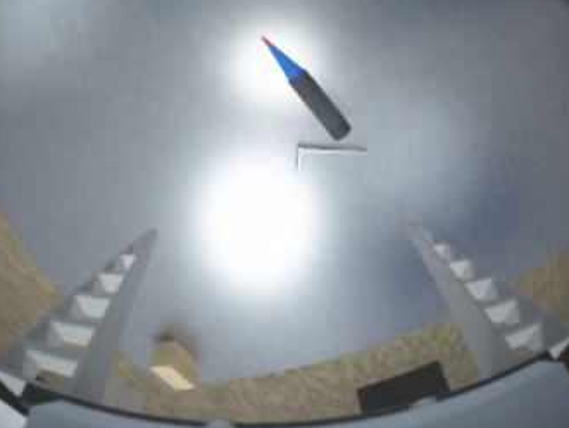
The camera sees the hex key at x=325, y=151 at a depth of 0.218 meters.
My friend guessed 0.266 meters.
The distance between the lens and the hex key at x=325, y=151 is 0.218 meters.
